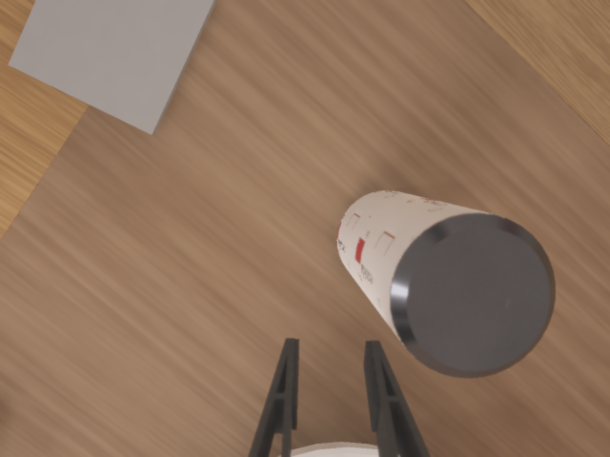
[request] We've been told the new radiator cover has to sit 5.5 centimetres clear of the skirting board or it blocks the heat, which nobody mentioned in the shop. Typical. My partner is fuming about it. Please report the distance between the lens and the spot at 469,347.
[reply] 16.5 centimetres
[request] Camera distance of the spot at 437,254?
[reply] 16 centimetres
